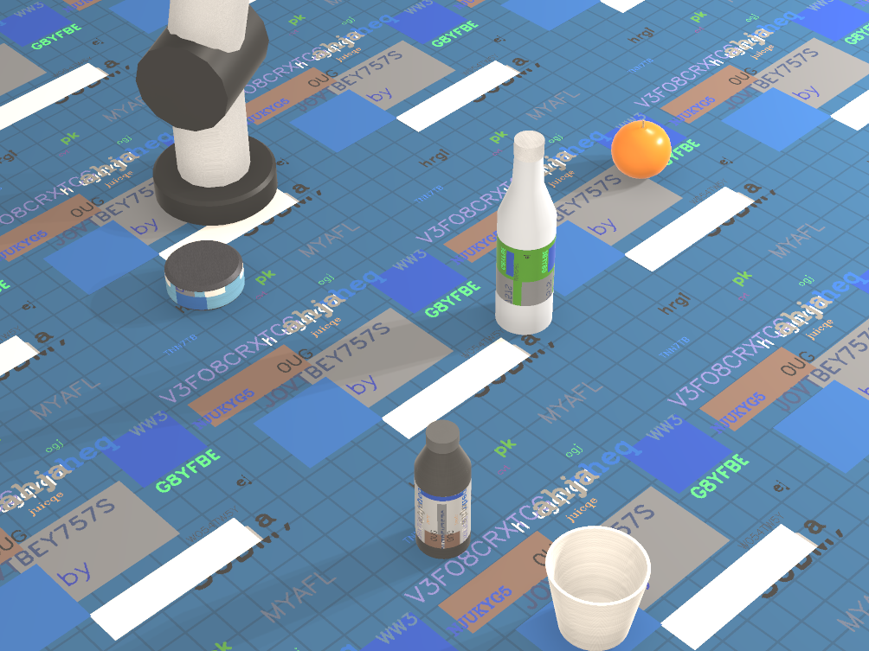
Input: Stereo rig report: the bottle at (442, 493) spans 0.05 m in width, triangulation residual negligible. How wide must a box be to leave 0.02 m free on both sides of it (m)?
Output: 0.09
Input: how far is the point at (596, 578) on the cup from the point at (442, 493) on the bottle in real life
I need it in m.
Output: 0.16
